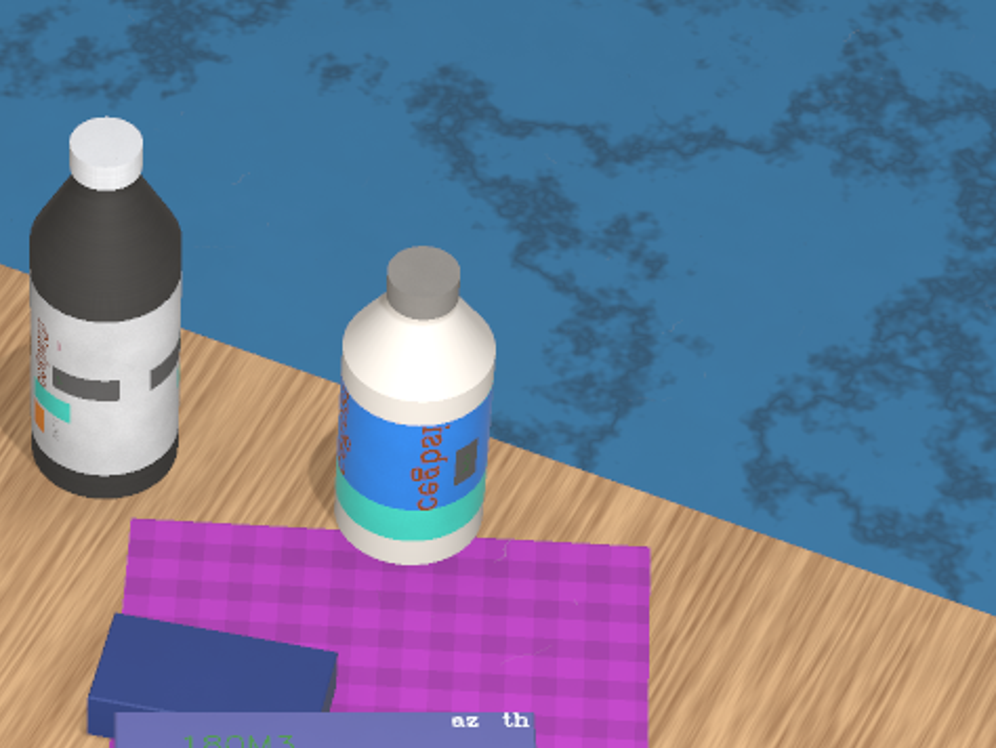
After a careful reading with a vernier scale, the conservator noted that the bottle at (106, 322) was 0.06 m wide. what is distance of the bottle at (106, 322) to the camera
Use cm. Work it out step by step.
True size: about 6.0 cm (as stated)
Edges: (30, 308), (179, 308)
Size in the image = 179 - 30 = 149 px
Focal length: about 5590 px
Distance = focal length * true size / size in the image = 5590 * 6.0 / 149 = 225.1 cm
